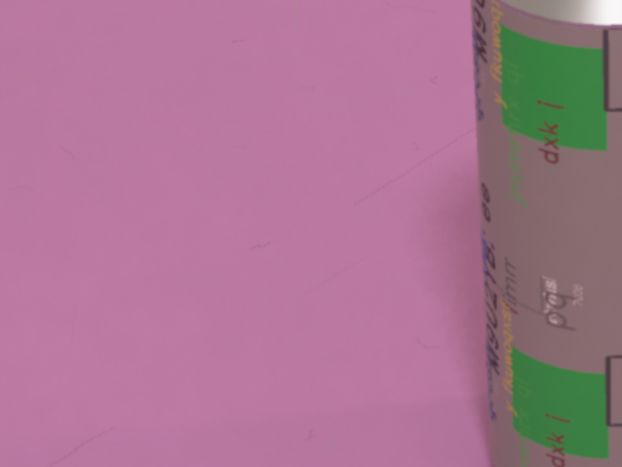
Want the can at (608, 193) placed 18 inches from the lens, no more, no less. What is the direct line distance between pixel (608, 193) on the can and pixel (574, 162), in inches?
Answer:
0.4 inches
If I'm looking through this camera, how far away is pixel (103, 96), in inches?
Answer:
27.7 inches
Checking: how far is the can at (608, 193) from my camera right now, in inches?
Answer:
19.5 inches
